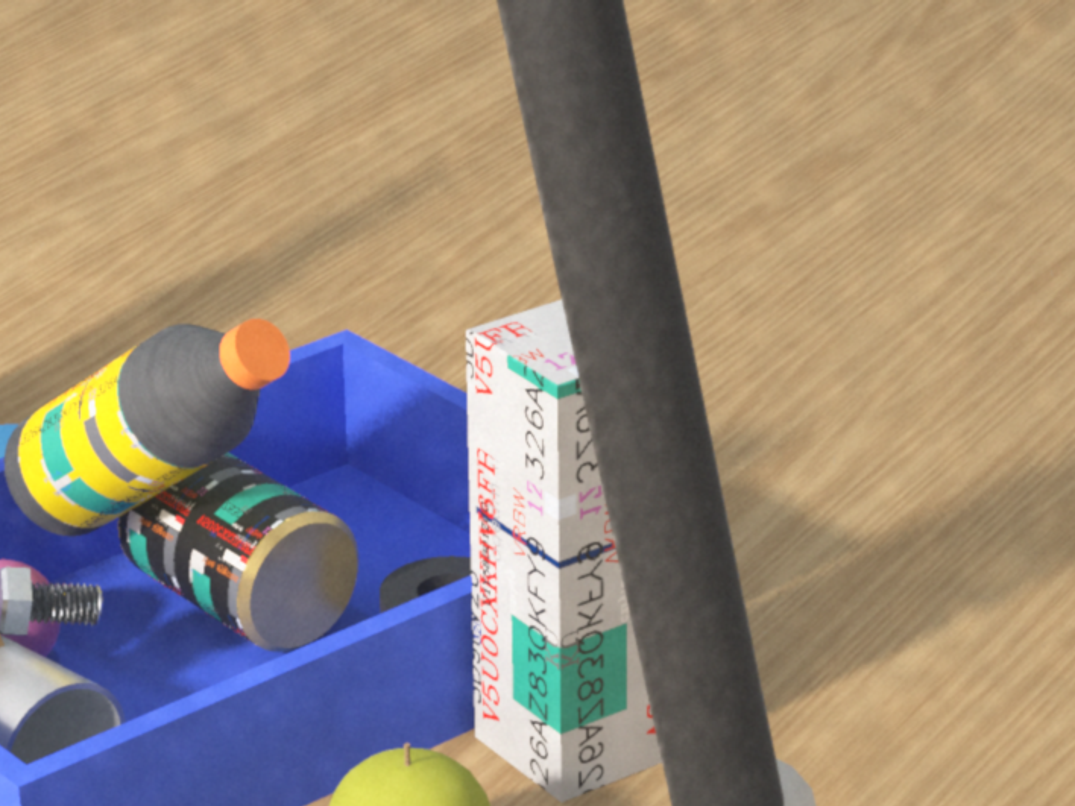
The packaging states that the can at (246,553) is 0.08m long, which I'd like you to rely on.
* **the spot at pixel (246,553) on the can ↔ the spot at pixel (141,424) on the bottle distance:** 0.07m.
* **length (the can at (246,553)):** 0.08m.
